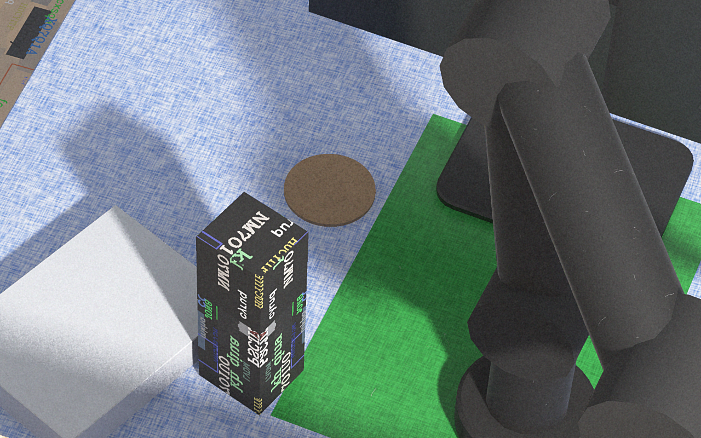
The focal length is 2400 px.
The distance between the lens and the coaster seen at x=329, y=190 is 7.6 feet.
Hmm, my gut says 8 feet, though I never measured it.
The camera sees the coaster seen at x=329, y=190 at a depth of 7.6 feet.
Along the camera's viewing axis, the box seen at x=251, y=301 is 6.6 feet out.
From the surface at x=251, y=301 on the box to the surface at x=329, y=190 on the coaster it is 1 foot.
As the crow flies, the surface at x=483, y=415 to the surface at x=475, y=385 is 0.1 feet.
